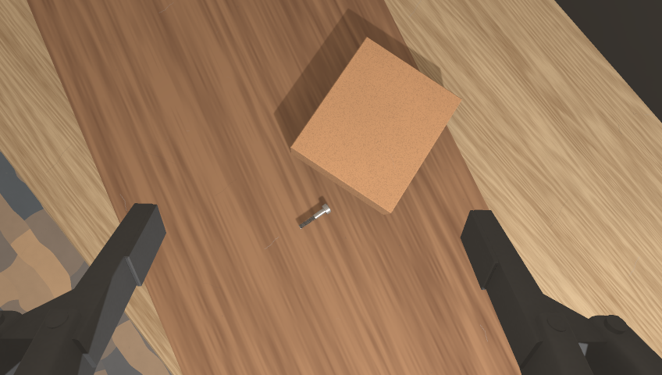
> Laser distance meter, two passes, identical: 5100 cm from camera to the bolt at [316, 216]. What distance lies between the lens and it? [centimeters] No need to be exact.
About 35 cm, going by the photo. Is 5100 cm a typo?
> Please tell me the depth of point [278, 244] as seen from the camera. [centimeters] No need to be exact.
35 cm
